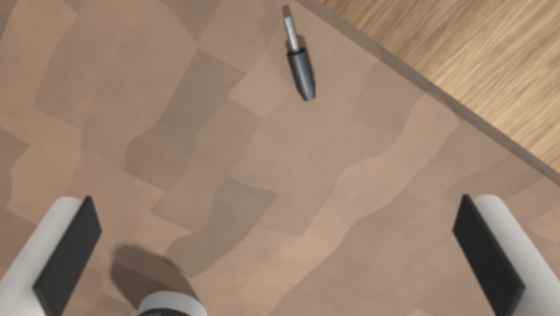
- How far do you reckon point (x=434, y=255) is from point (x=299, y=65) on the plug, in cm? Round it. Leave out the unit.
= 17
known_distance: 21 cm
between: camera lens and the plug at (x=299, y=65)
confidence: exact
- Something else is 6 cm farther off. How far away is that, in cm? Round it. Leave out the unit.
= 27
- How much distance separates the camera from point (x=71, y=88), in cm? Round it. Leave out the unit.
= 23
